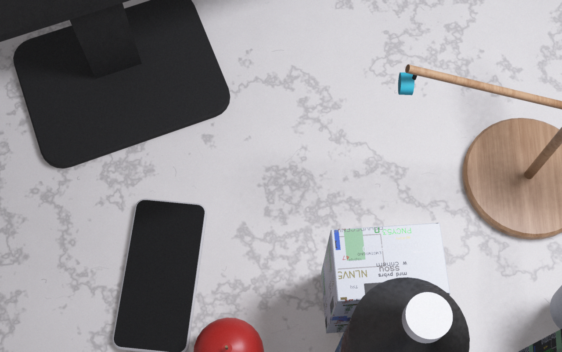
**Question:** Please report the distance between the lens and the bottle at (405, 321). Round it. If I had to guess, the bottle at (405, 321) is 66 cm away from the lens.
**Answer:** 50 cm

